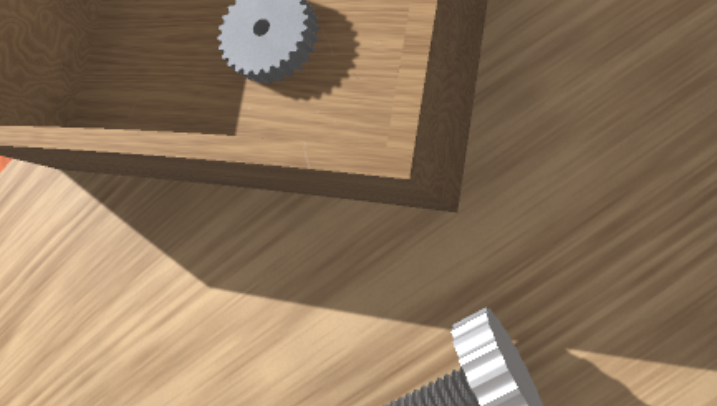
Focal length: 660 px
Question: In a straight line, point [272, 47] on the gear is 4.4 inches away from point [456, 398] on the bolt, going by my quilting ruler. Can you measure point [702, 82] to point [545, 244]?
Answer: 2.5 inches

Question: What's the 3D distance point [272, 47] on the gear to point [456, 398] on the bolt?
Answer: 4.4 inches

